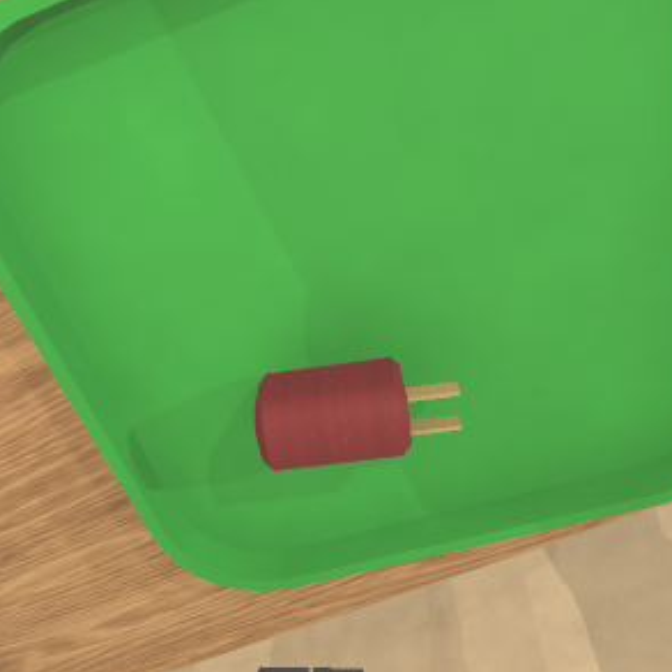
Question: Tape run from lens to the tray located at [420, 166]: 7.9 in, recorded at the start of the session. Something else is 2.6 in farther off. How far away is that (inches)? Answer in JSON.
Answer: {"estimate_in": 10.5}

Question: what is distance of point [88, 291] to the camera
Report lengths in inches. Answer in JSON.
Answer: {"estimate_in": 8.4}

